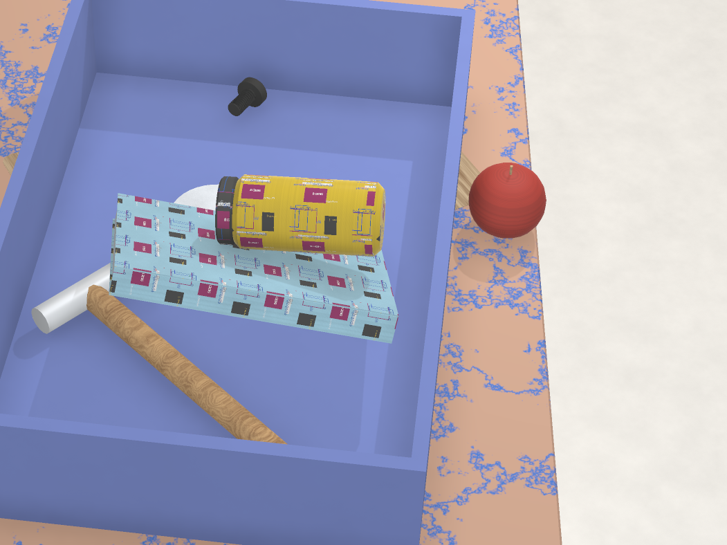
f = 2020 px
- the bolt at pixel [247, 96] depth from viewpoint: 2.06 m
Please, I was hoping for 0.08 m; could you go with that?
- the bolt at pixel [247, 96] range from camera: 2.06 m
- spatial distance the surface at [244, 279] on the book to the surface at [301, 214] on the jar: 0.08 m
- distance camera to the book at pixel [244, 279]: 1.75 m
